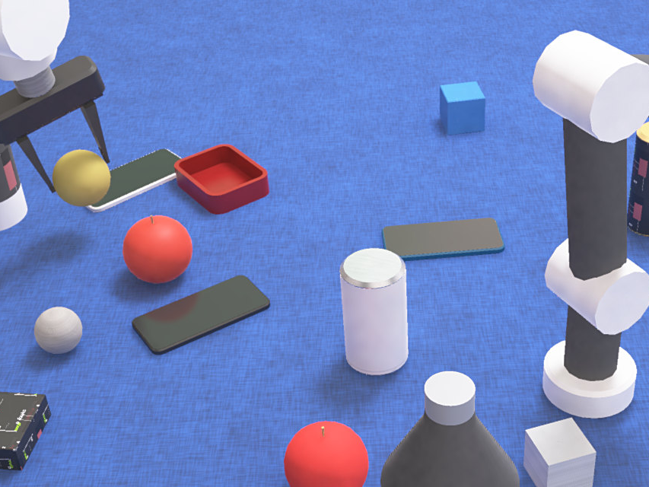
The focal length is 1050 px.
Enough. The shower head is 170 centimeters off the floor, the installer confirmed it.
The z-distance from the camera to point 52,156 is 153.5 centimeters.
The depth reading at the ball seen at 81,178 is 126.7 centimeters.
